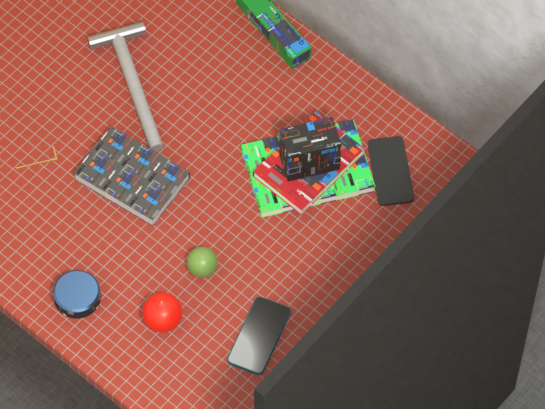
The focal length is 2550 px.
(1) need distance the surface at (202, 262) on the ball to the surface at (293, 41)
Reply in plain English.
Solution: Straight-line distance, the surface at (202, 262) on the ball to the surface at (293, 41): 0.51 metres.
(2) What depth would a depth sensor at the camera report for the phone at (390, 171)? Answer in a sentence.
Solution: Seen from the camera, the phone at (390, 171) lies at a depth of 4.76 metres.
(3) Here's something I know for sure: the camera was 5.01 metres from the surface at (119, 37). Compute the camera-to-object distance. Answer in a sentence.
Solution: The surface at (119, 37) has a depth from the camera of 5.01 metres.
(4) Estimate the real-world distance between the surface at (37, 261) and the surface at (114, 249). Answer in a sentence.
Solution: The straight-line distance between the surface at (37, 261) and the surface at (114, 249) is 0.15 metres.
